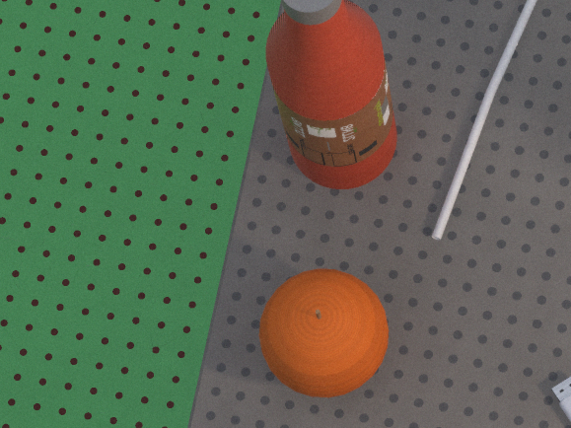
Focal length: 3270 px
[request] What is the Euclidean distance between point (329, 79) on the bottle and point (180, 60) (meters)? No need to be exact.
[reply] 0.9
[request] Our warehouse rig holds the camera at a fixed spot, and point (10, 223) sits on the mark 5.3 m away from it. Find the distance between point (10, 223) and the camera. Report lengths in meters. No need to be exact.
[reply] 5.3
